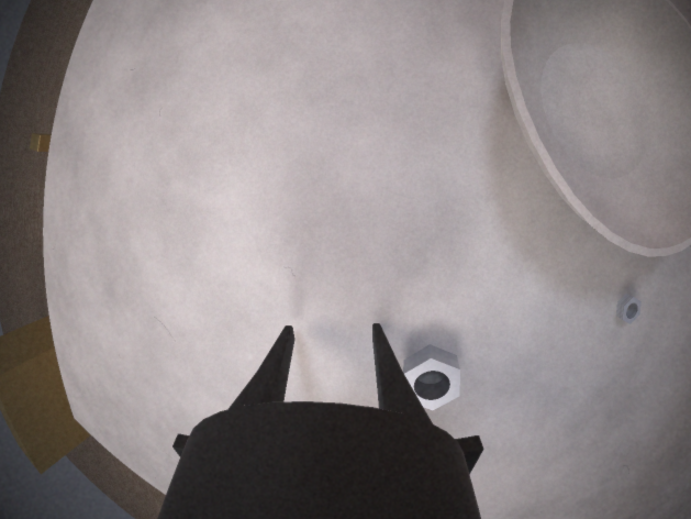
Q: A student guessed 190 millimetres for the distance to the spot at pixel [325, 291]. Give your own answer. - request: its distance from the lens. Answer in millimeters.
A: 143 millimetres
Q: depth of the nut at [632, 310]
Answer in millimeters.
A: 108 millimetres
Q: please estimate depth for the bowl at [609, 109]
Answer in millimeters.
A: 92 millimetres
